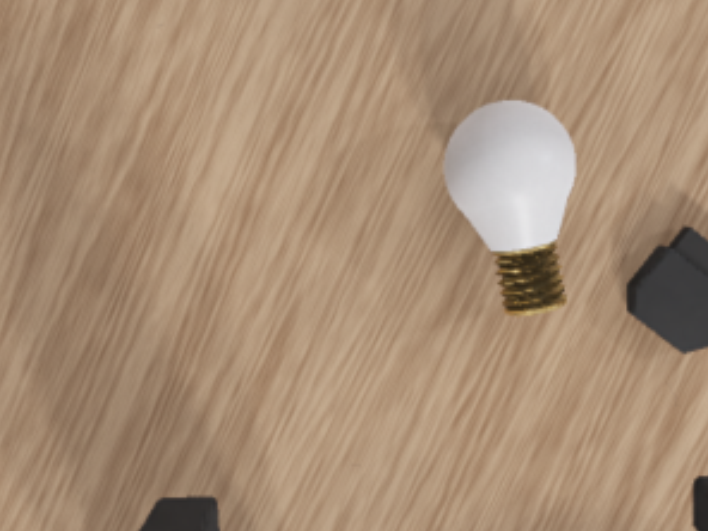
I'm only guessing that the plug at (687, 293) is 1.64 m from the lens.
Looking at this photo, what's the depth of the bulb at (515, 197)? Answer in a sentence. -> The camera is separated from the bulb at (515, 197) by 0.211 m.
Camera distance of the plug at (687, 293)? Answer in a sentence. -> The z-distance from the camera to the plug at (687, 293) is 0.237 m.
